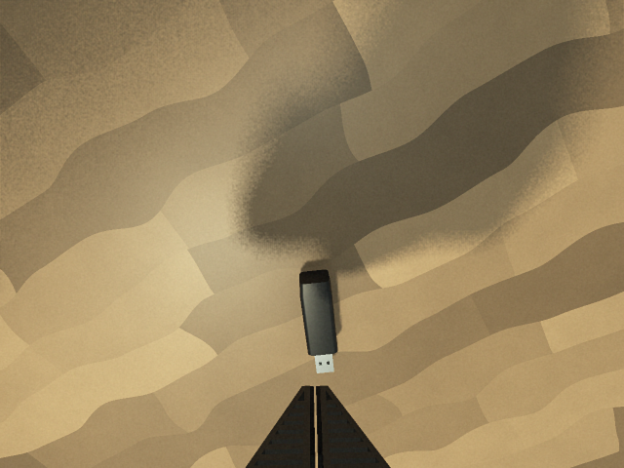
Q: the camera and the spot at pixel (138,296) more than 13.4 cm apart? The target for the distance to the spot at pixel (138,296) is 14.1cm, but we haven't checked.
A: Yes
